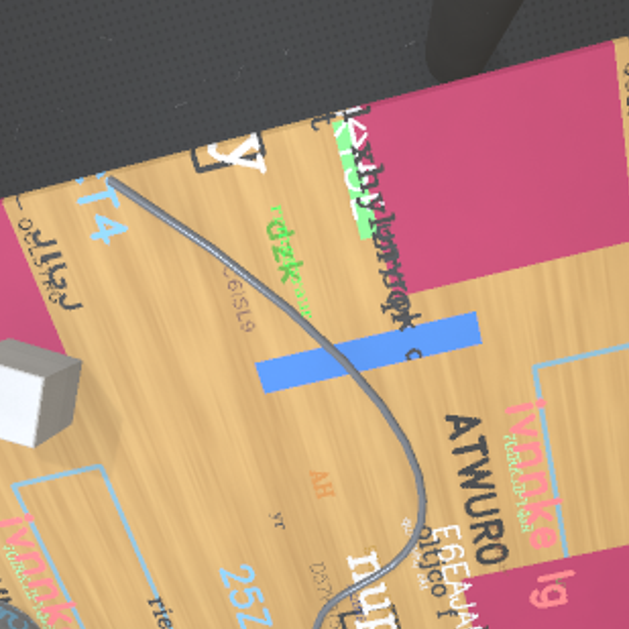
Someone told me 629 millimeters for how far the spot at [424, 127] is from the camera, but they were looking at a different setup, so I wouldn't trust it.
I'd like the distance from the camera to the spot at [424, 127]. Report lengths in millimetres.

Depth: 240 millimeters.

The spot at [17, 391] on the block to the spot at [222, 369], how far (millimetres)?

The distance is about 76 millimeters.

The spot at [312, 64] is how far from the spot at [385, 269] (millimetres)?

Looks like 771 millimeters.

